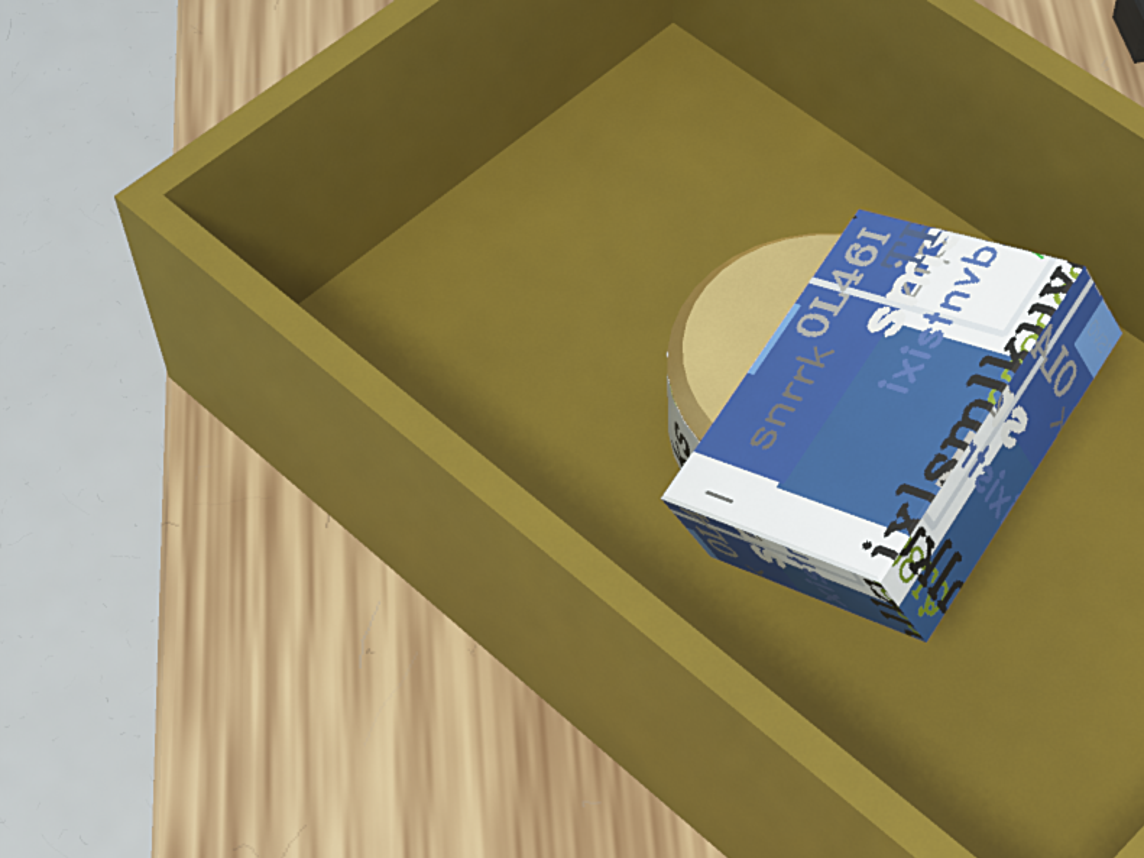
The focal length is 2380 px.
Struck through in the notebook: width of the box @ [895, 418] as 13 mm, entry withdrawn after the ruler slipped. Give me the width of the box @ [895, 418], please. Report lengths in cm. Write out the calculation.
Distance from the camera ≈ 56.2 cm
Edge pixels: (774, 333), (1021, 489)
Apparent size = √((1021 - 774)² + (489 - 333)²) = 292 px
True size = distance from the camera · apparent size / focal length = 56.2 · 292 / 2380 = 6.9 cm
